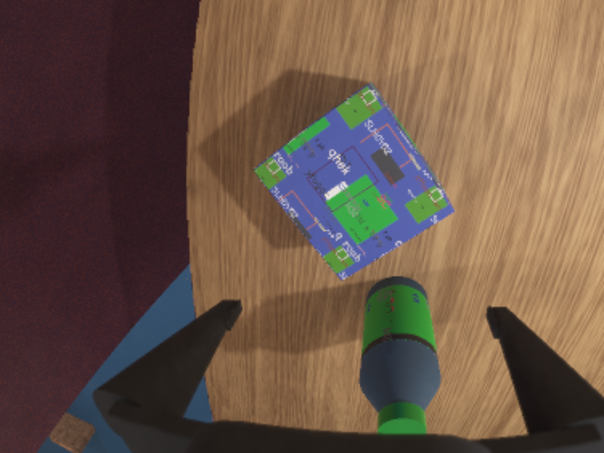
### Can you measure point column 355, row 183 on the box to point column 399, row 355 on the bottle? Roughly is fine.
11 cm

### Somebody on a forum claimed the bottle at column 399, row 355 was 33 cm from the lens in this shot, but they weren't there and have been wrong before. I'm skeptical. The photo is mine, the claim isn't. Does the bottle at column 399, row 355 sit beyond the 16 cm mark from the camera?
yes

